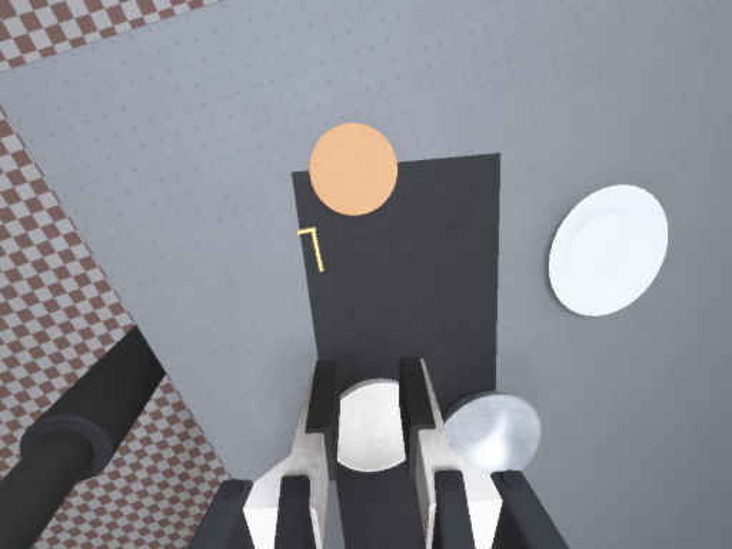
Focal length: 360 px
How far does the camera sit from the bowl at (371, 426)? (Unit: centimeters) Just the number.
48.2

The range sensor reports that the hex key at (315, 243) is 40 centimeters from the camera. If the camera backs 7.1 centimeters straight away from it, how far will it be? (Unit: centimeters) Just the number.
47.1

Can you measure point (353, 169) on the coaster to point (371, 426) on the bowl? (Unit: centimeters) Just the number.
32.9

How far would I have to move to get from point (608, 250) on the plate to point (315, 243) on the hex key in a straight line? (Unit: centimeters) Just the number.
37.8

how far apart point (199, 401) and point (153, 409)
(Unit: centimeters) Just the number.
115.9

